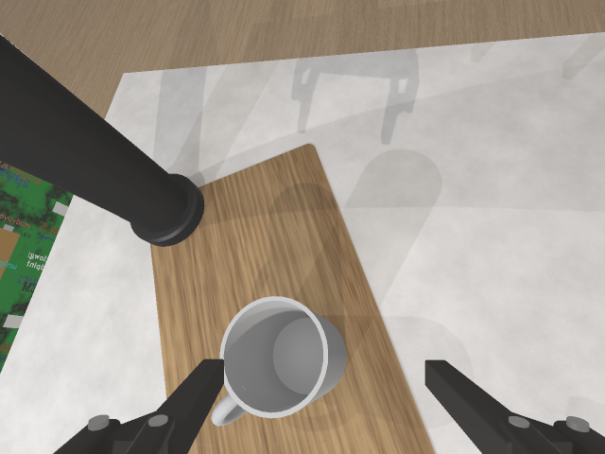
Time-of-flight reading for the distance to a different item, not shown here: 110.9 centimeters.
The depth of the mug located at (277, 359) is 31.4 centimeters.
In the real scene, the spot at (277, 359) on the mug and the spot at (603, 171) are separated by 35.8 centimeters, point to point.
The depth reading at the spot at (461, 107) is 37.3 centimeters.
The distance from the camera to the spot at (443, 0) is 166.2 centimeters.
